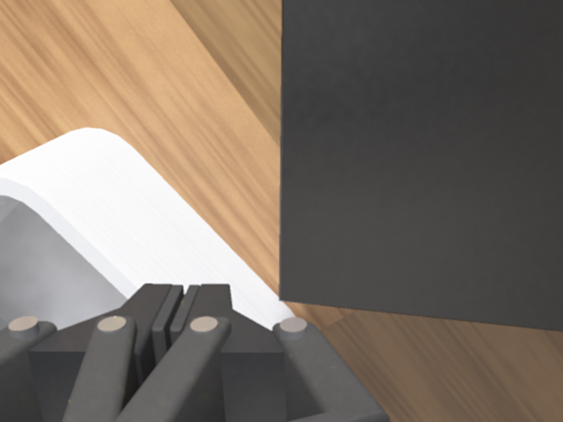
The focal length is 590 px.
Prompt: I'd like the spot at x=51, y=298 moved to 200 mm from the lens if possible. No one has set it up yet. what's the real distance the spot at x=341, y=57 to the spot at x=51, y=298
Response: 178 mm

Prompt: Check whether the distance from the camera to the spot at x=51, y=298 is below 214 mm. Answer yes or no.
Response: No

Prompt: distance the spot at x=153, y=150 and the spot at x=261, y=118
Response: 45 mm

